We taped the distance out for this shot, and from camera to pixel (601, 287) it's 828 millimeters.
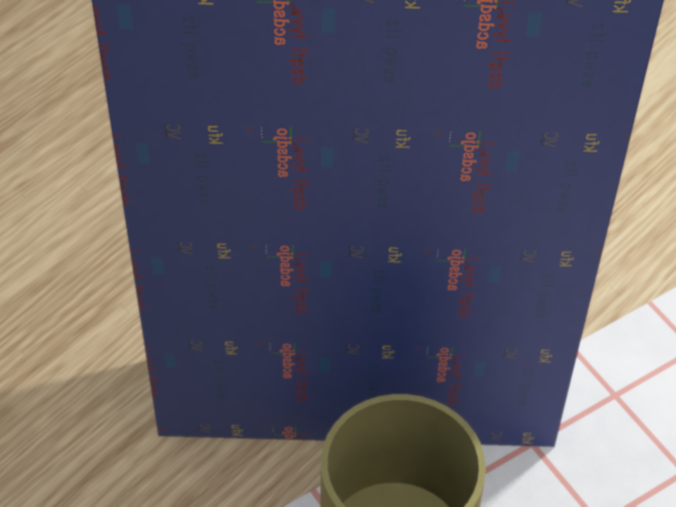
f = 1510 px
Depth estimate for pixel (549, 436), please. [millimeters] Relative to the camera, pixel (549, 436) sits at a depth of 753 millimeters.
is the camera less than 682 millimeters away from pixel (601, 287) No
